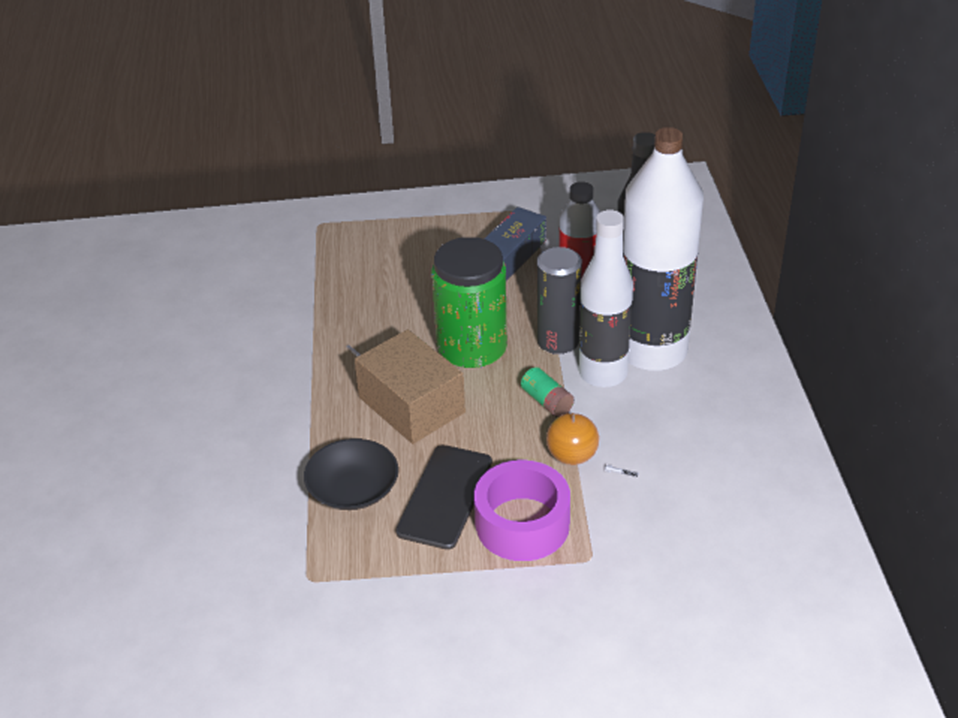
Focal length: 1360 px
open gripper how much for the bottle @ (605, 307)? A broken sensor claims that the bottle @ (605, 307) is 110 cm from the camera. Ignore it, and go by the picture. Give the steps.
Depth: about 157.6 cm
Edge pixels: (580, 298), (630, 299)
Apparent span = sqrt((630 - 580)^2 + (299 - 298)^2) = 50 px
Actual span = depth * apparent span / focal length = 157.6 * 50 / 1360 = 5.8 cm
